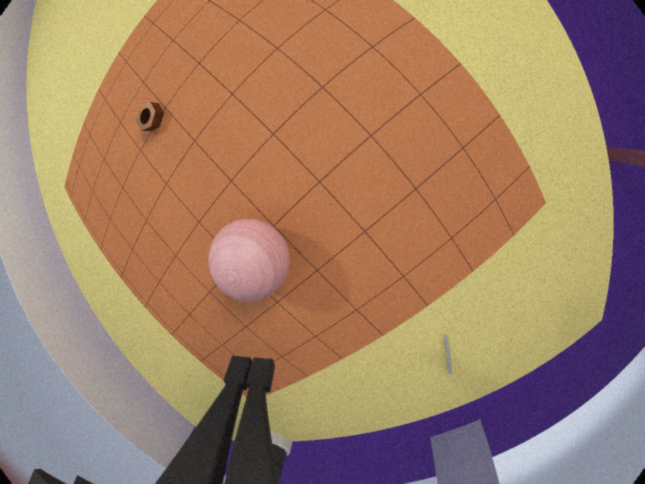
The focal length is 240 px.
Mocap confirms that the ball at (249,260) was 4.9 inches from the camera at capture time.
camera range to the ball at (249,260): 4.9 inches
